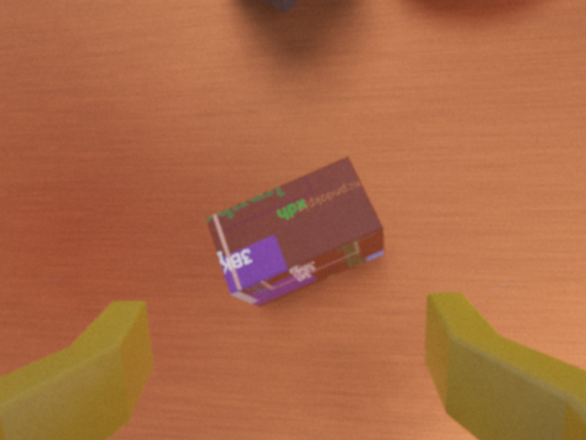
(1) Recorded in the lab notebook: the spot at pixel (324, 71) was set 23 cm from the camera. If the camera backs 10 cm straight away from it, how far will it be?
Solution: That comes to 33 cm.
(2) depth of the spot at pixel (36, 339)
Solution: It's 21.9 cm away.
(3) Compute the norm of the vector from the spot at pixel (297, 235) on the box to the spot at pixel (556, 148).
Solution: Straight line: 11.8 cm.
